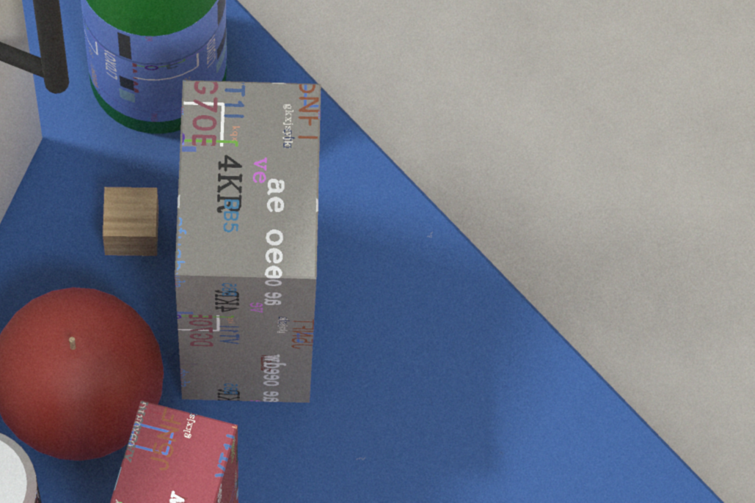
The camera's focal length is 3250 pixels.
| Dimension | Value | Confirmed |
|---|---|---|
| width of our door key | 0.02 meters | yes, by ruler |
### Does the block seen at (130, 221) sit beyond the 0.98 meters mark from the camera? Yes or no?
yes

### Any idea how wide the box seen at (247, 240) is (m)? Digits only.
0.06

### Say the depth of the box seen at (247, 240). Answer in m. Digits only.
1.39

